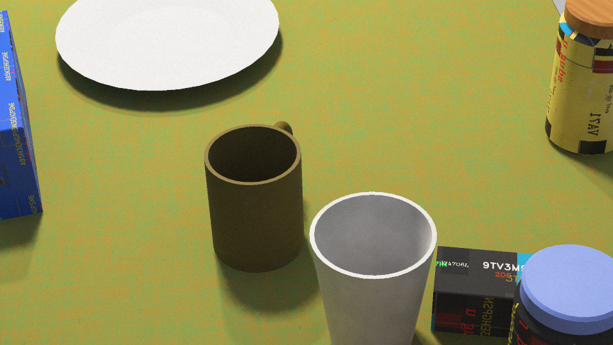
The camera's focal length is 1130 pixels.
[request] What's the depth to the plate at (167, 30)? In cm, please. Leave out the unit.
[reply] 109.6
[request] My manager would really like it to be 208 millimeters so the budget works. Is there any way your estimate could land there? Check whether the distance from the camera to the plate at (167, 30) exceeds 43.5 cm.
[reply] Yep
